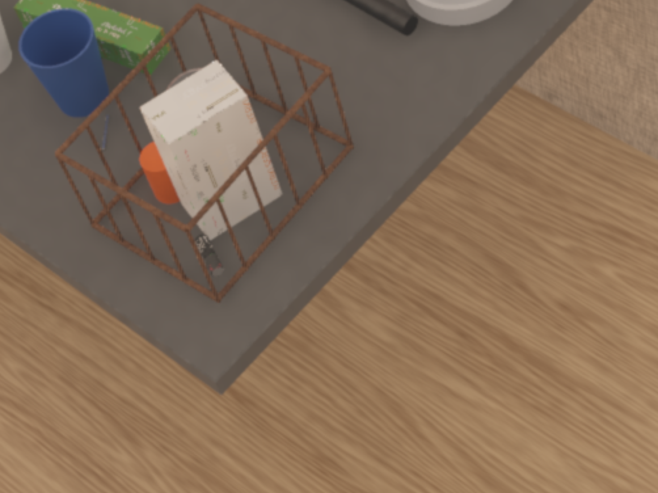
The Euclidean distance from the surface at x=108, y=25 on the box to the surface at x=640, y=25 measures 74 centimetres.
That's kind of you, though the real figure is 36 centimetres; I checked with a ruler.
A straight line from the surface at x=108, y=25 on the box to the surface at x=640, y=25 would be 36 centimetres long.
